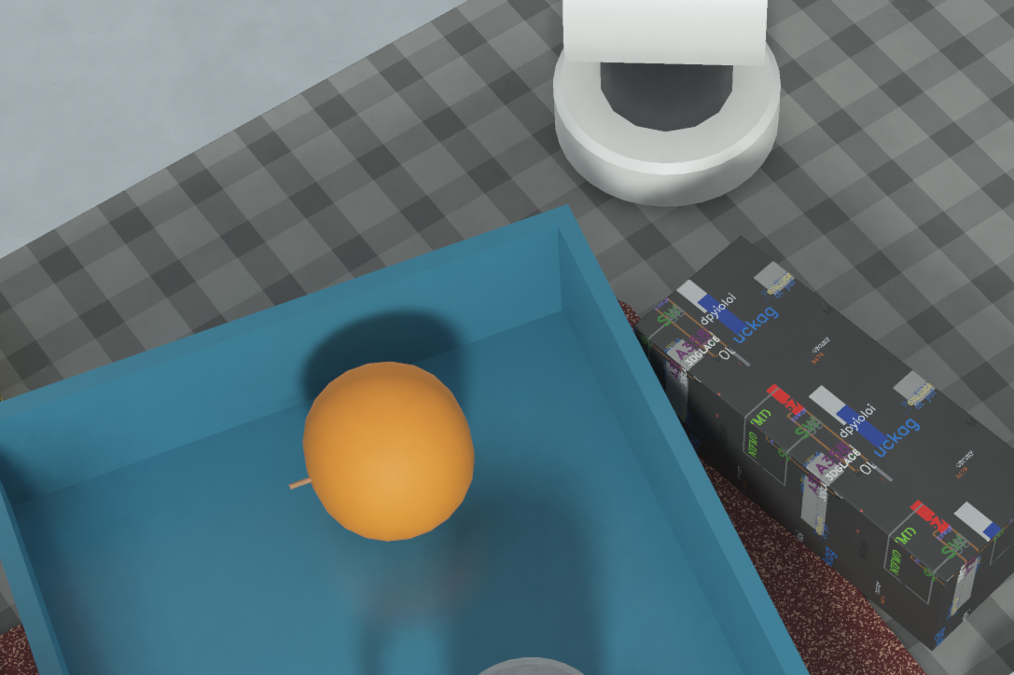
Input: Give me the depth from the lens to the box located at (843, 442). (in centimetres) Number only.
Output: 117.9
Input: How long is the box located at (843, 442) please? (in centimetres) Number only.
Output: 20.1
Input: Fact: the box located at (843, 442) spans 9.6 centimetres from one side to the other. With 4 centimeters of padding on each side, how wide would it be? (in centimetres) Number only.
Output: 17.6
